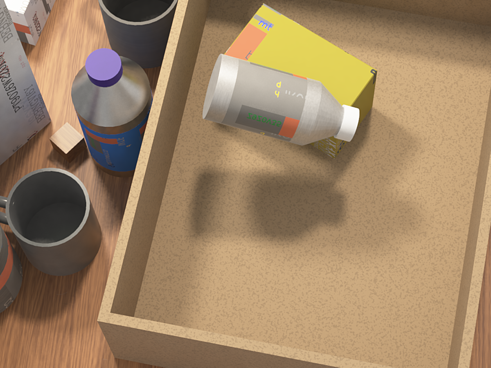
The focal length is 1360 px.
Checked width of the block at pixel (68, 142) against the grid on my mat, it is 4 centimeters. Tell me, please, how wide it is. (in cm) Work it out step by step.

Actual size ≈ 4.0 cm (given)
Answer: 4.0 cm
